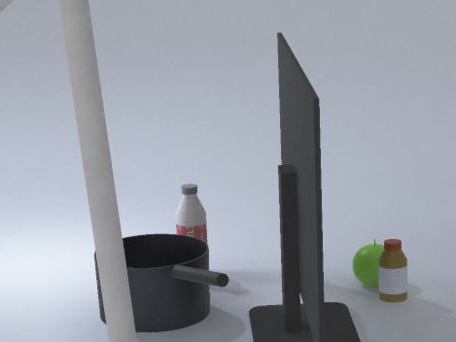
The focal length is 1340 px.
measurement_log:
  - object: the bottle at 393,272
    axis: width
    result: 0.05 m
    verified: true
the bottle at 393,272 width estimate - 0.05 m
